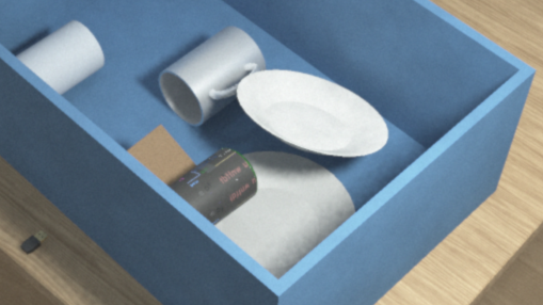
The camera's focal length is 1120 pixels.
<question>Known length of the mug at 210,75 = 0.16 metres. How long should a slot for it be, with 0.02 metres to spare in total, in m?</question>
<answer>0.18 metres</answer>
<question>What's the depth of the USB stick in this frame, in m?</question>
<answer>1.52 metres</answer>
